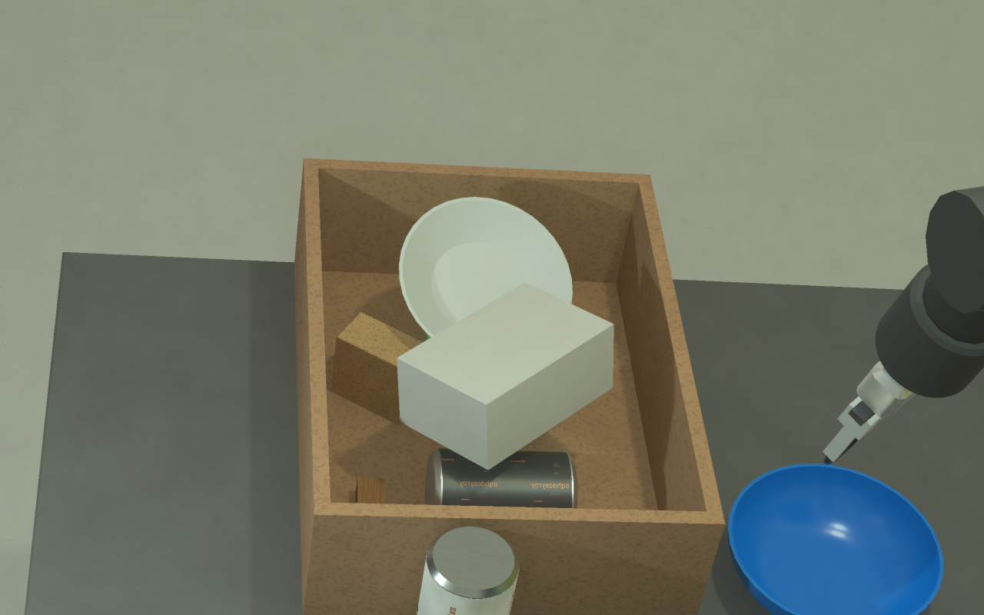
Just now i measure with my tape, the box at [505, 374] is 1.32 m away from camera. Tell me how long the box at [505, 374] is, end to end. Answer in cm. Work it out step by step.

Distance from the camera: about 132.0 cm, as given
Edges: (417, 430), (592, 314)
Size in pixels = sqrt((592 - 417)^2 + (430 - 314)^2) = 210 px
Focal length: about 2130 px
True size = distance from the camera * size in pixels / focal length = 132.0 * 210 / 2130 = 13.0 cm
